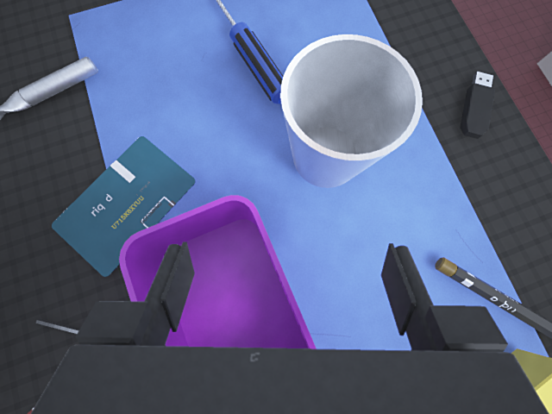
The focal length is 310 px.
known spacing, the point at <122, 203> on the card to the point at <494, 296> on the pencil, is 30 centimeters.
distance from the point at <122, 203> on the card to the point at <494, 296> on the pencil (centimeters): 30
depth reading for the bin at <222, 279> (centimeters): 24
